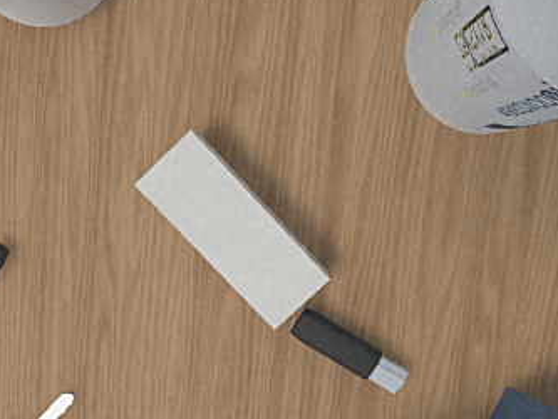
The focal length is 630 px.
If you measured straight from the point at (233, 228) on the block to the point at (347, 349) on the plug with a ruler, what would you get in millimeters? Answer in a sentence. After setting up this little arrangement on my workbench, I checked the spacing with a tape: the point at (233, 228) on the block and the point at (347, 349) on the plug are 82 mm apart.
The point at (233, 228) on the block and the point at (347, 349) on the plug are 82 mm apart.
